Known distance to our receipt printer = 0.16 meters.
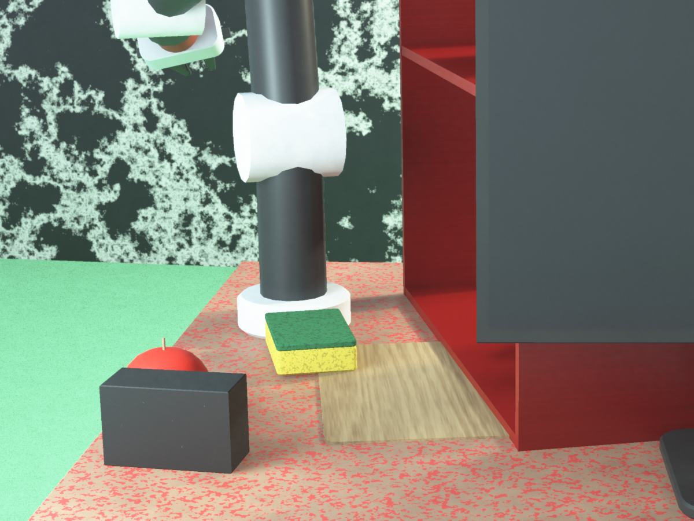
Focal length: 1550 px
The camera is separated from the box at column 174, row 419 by 1.188 meters.
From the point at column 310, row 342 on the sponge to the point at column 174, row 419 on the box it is 0.251 meters.
